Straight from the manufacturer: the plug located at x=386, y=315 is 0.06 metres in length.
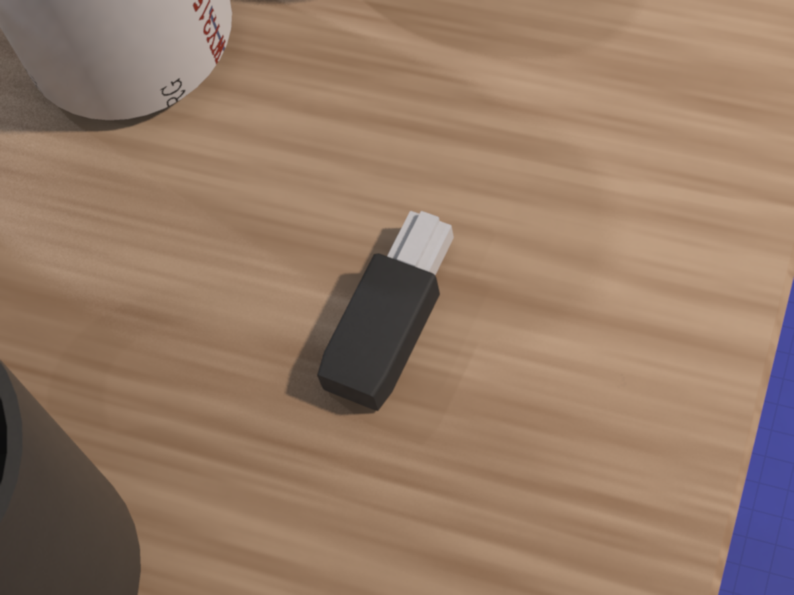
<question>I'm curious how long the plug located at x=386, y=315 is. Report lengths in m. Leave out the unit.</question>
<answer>0.06</answer>
